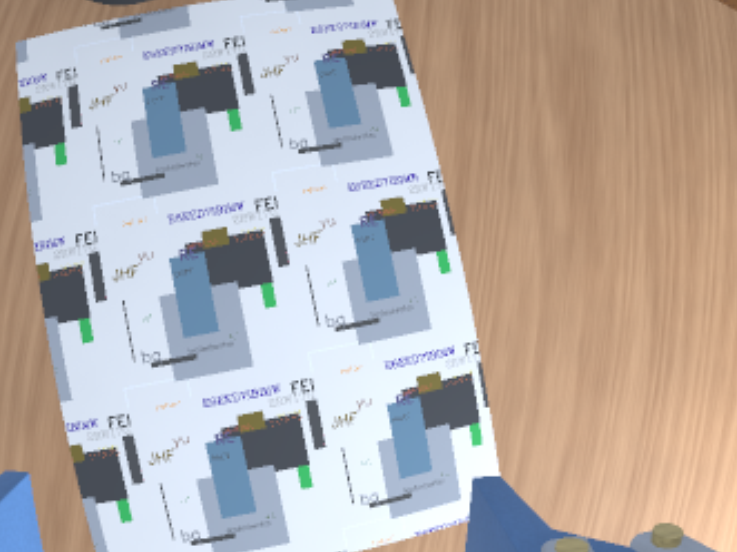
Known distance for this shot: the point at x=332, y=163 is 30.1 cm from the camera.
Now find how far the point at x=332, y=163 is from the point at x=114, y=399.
Straight line: 15.8 cm.
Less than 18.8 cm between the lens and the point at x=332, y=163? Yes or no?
No.
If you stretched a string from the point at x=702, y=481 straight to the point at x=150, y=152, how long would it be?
38 cm
